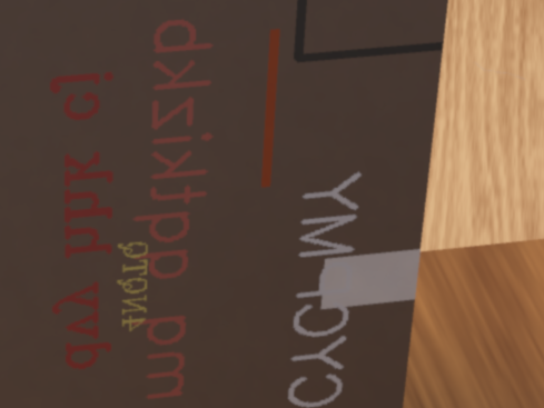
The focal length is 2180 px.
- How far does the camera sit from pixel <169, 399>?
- about 45.8 centimetres
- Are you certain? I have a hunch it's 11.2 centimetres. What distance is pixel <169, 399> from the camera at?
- about 45.8 centimetres
